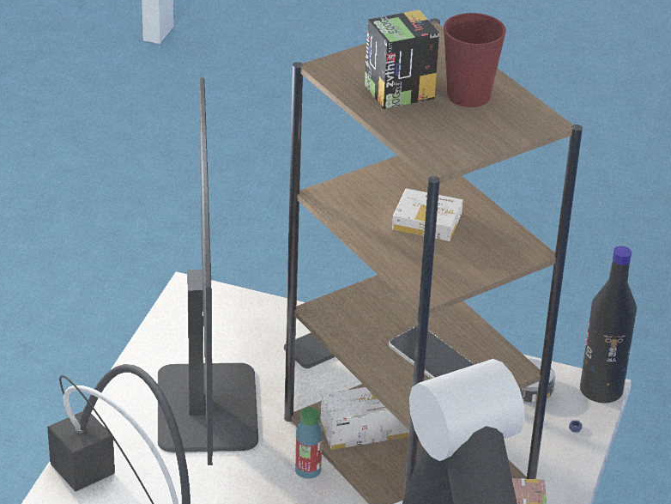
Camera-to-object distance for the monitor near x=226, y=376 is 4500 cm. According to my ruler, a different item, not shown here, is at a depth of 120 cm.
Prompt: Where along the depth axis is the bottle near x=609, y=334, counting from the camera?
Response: Close to 332 cm.

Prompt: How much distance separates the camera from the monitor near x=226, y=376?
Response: It looks closer to 341 cm, so I'd double-check that 4500 cm.

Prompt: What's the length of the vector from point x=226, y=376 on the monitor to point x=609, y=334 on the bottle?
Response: 66 cm or so.

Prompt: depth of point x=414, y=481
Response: Looks like 275 cm.

